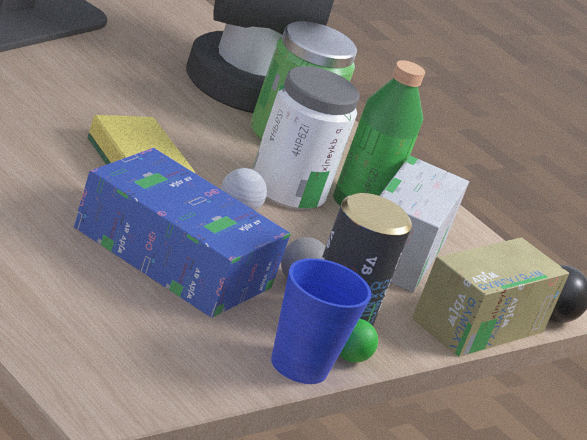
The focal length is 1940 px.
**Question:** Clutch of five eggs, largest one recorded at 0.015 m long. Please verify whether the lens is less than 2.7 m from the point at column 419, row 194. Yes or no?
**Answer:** Yes

